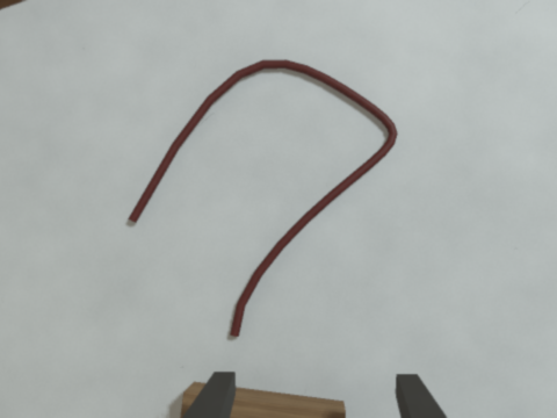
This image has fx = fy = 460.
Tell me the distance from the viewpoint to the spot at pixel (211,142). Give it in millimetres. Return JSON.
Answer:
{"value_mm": 218}
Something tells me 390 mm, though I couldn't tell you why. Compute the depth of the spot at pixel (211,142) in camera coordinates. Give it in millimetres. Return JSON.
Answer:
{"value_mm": 218}
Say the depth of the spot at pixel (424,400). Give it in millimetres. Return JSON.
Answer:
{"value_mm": 136}
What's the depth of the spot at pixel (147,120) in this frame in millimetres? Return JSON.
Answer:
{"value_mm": 222}
